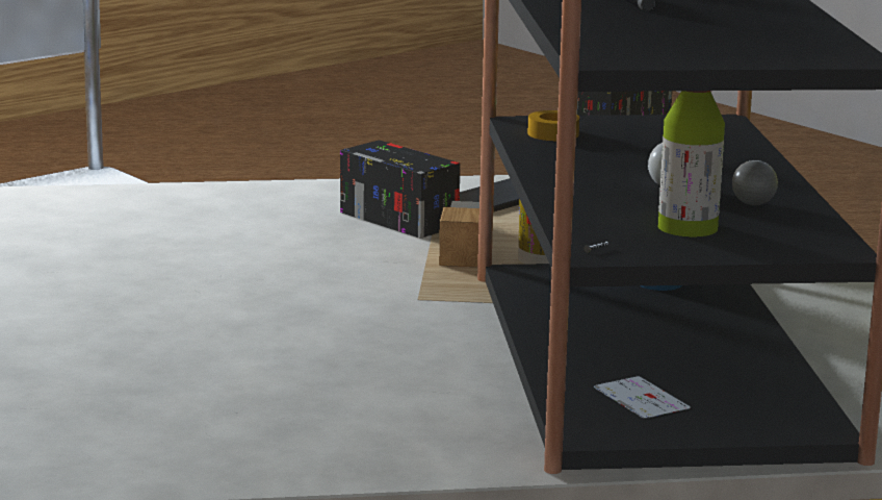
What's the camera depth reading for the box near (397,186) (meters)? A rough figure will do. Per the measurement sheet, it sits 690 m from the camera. It looks closer to 2.4 m, so I'd double-check that 690 m.
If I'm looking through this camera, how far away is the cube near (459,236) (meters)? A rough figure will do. It's about 2.2 m away.
